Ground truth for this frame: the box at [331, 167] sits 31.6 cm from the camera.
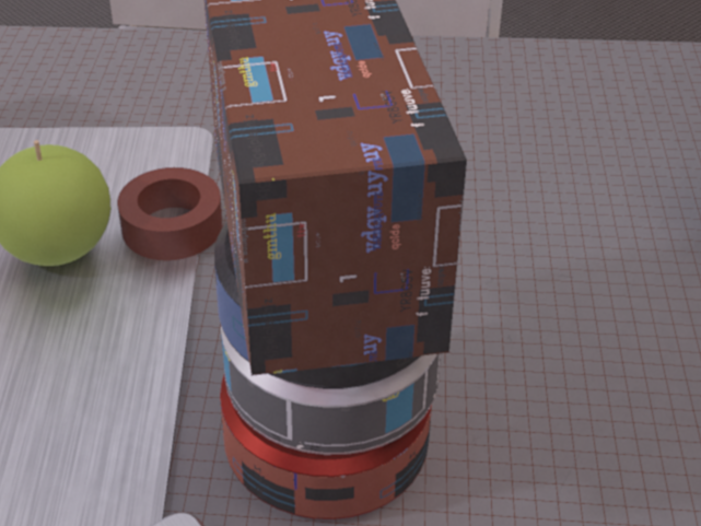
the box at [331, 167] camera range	31.6 cm
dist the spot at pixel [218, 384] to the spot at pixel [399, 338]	16 cm
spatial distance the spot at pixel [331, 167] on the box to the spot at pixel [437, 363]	14 cm
